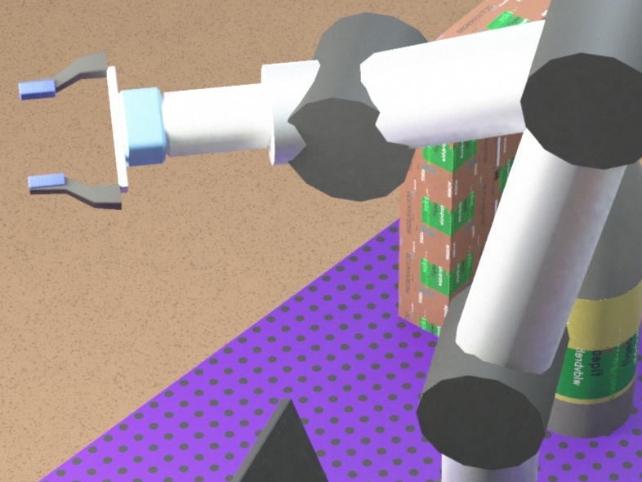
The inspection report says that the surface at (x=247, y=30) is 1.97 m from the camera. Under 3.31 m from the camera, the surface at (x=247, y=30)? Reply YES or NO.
YES
